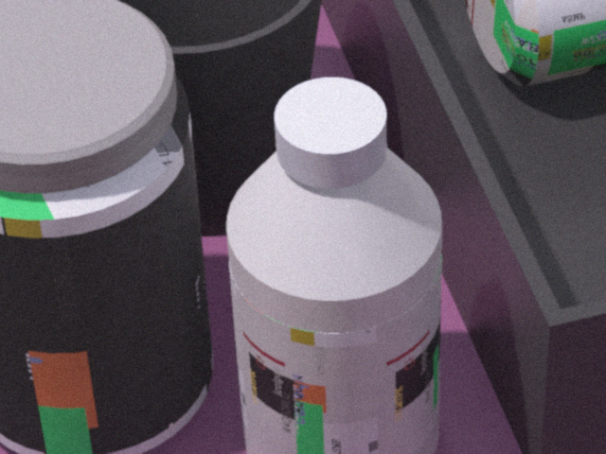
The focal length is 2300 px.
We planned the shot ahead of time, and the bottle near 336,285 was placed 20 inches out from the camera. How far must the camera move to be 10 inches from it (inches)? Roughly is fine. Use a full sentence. Going by the figure you gave, it's 10 inches.
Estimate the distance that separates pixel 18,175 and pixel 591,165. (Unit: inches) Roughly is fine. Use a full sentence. Going straight from pixel 18,175 to pixel 591,165 covers 8 inches.
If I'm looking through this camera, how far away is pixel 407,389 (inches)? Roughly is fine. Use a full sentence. Pixel 407,389 has a depth from the camera of 21 inches.
